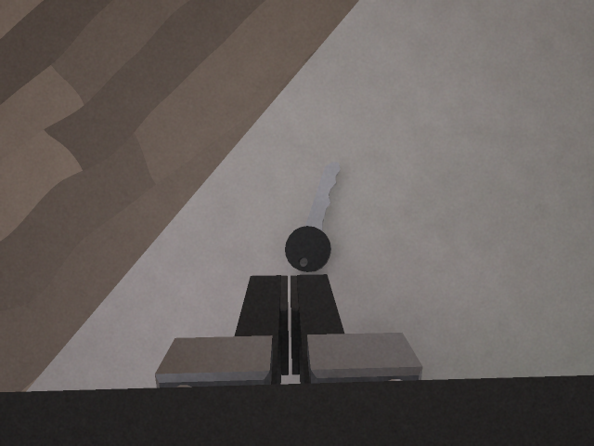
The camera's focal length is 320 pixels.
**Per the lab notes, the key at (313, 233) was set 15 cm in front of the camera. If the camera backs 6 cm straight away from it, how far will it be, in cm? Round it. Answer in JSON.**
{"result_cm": 21}

